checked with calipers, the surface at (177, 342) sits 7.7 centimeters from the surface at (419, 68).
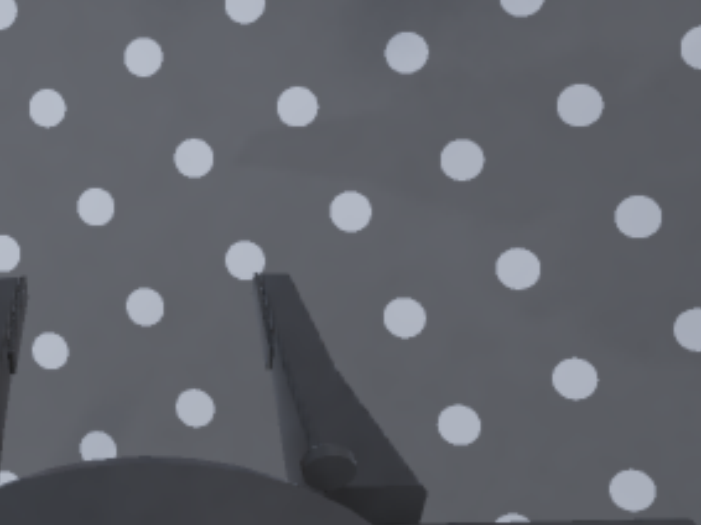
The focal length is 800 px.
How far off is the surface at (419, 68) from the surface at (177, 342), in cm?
7.7 centimeters
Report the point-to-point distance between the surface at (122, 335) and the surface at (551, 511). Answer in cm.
about 9.3 centimeters
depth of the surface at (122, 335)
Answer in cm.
about 17.4 centimeters
